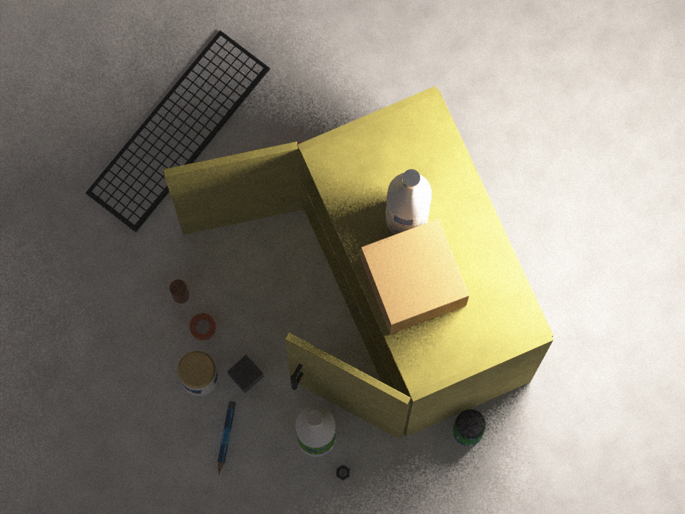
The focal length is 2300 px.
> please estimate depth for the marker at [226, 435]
~14.9ft
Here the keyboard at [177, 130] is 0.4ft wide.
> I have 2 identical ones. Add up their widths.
0.8ft
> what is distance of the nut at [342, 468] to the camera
~13.8ft
